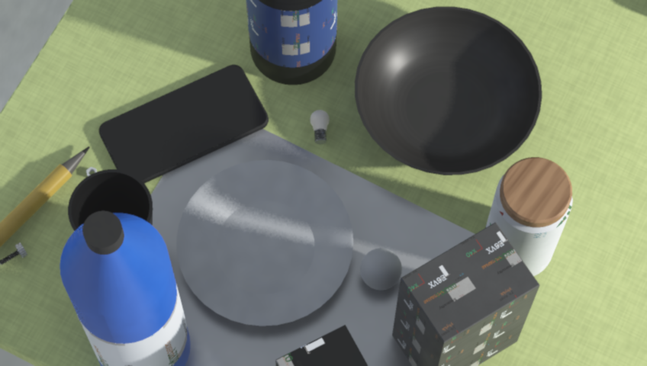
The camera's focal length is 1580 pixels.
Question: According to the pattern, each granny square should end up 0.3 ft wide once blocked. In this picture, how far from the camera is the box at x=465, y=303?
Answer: About 4.4 ft.

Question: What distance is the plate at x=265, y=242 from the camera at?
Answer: I'd say 5 ft.

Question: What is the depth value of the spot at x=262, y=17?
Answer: Roughly 4.9 ft from the viewpoint.

